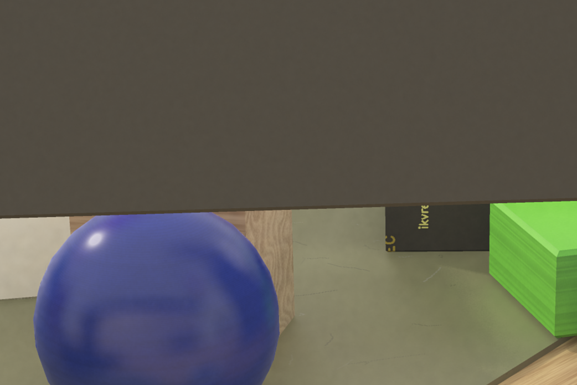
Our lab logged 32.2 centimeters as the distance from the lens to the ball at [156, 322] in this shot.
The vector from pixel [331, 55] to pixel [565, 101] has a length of 3.8 centimeters.
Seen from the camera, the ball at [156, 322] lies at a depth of 32.2 centimeters.
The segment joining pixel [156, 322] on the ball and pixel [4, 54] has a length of 9.9 centimeters.
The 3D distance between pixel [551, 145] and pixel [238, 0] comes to 5.6 centimeters.
